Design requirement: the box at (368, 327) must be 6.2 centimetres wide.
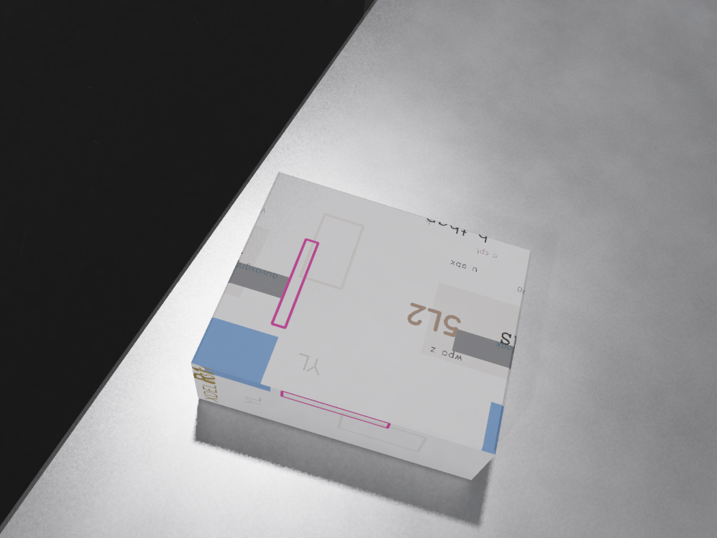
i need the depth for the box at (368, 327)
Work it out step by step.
Real size ~ 8.2 cm
Opposite edges: (228, 281), (511, 366)
Apparent size = sqrt((511 - 228)**2 + (366 - 281)**2) = 295 px
Focal length ~ 710 px
Distance from the camera = focal length * real size / apparent size = 710 * 8.2 / 295 = 19.7 cm
